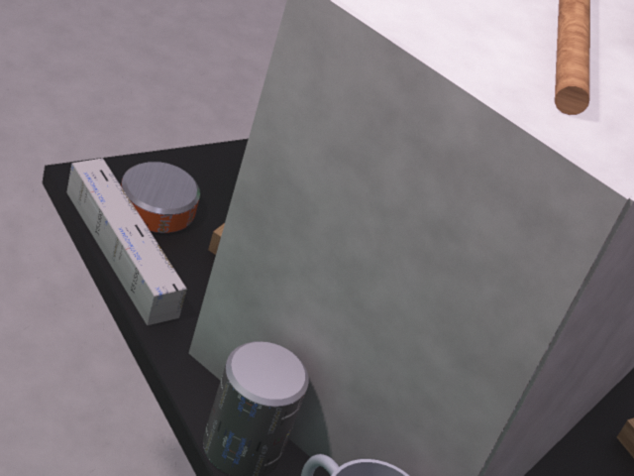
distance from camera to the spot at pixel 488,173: 95 centimeters.
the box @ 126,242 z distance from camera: 129.9 centimeters.
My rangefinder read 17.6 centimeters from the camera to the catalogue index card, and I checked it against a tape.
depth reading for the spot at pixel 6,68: 273.7 centimeters.
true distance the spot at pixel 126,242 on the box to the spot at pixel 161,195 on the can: 9.7 centimeters.
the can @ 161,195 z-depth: 137.8 centimeters.
